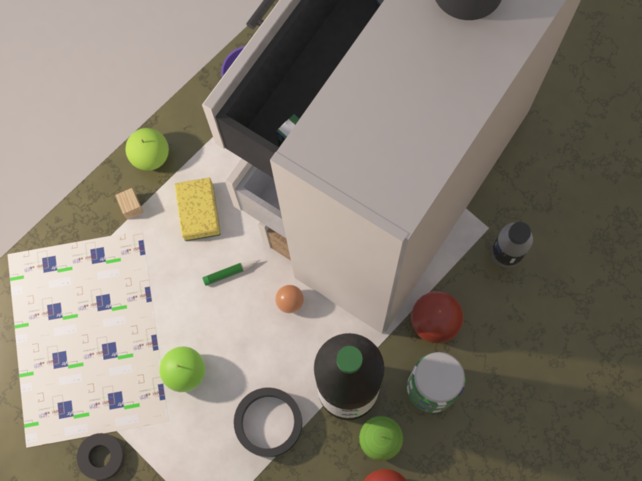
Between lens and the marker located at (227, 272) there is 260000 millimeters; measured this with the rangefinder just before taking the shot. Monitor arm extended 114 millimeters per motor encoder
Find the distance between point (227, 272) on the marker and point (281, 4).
Somewhere around 533 millimeters.
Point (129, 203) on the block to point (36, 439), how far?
Somewhere around 374 millimeters.
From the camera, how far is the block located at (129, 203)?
Looks like 1477 millimeters.
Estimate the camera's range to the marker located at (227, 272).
About 1462 millimeters, going by the photo. Is 260000 millimeters a typo?
